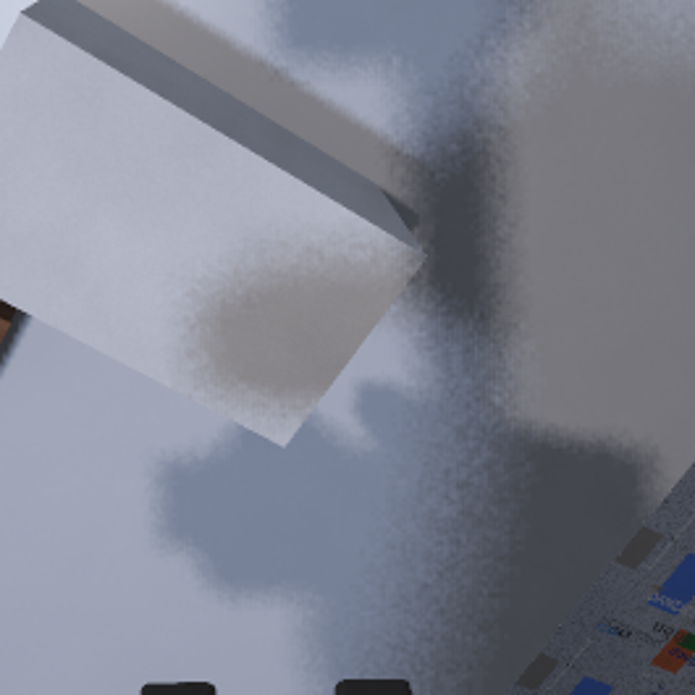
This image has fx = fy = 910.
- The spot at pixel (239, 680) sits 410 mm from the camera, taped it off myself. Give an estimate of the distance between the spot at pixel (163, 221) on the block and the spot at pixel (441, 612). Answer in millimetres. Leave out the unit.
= 240
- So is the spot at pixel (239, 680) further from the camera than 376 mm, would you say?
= yes
